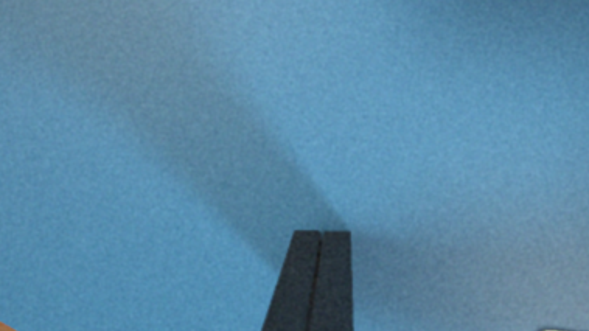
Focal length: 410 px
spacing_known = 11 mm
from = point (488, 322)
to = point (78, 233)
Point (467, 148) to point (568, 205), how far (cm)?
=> 3.1cm.
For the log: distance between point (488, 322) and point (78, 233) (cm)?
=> Roughly 11.4cm. The 11 mm figure must have the wrong number or unit.
